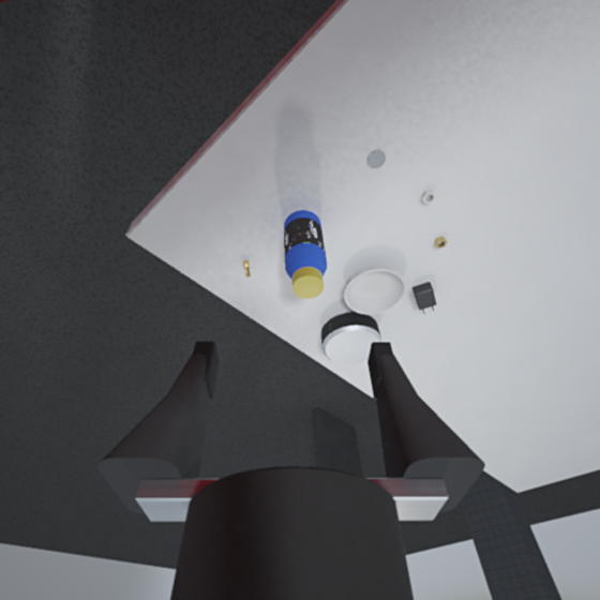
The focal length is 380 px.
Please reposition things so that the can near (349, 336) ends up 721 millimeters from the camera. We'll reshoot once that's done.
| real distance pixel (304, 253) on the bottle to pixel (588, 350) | 556 millimeters |
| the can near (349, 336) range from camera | 521 millimeters |
